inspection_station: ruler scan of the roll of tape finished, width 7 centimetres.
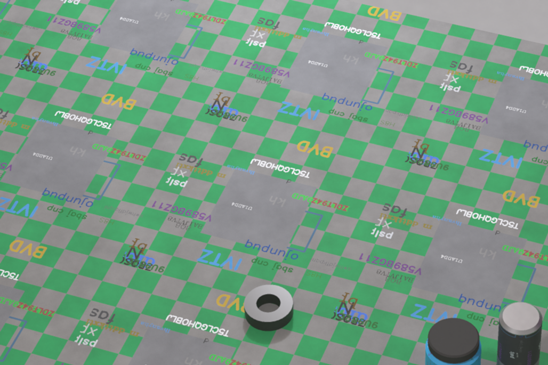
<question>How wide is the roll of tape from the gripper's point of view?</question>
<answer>7 centimetres</answer>
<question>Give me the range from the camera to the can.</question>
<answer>280 centimetres</answer>
